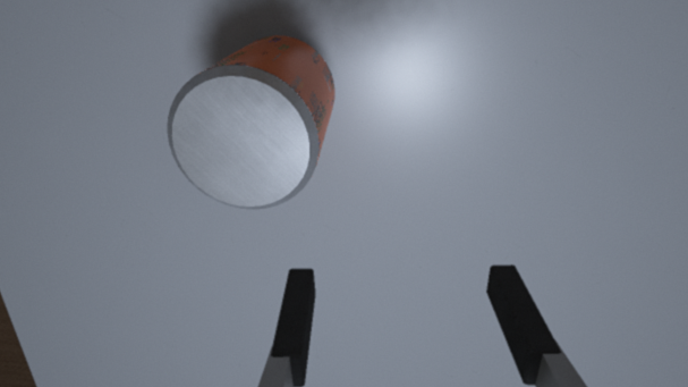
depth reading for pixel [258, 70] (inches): 7.5
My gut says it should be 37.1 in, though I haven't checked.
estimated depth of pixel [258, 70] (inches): 7.5
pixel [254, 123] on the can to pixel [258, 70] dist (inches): 0.9
